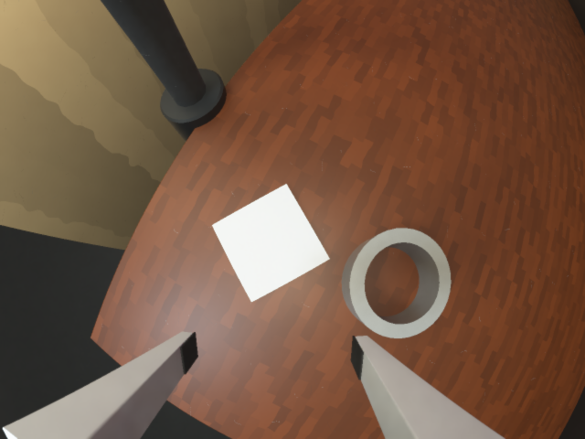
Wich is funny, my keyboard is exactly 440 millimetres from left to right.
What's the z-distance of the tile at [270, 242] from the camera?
Roughly 283 millimetres.

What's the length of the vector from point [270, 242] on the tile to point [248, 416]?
Roughly 205 millimetres.

